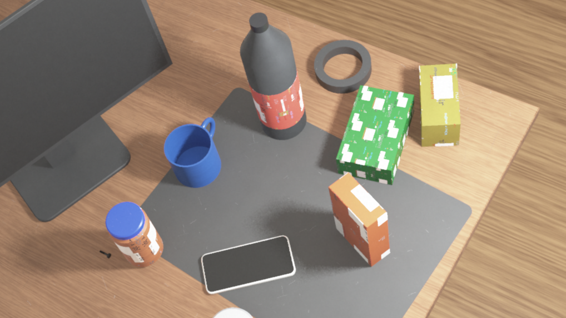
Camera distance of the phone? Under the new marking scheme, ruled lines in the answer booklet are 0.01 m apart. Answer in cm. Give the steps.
Real span ≈ 7.5 cm
Opposite edges: (242, 245), (252, 284)
Span in pixels = √((252 - 242)² + (284 - 245)²) = 40 px
Focal length ≈ 900 px
Depth = focal length × real span / span in pixels = 900 × 7.5 / 40 = 168.8 cm
